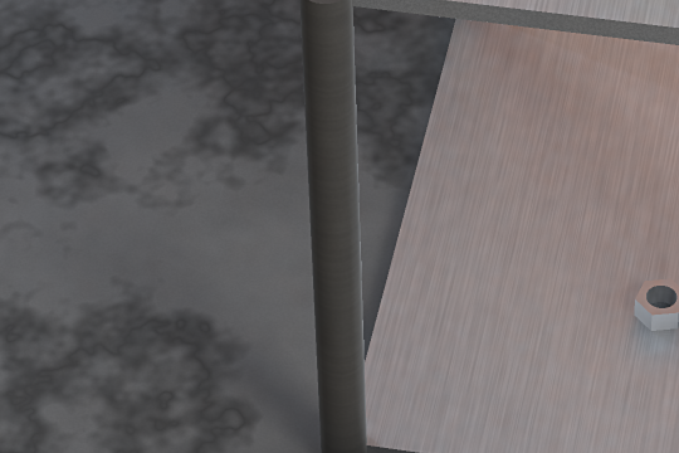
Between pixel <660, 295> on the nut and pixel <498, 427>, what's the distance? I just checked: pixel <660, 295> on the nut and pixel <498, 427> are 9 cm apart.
9 cm
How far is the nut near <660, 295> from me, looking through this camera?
127.8 cm
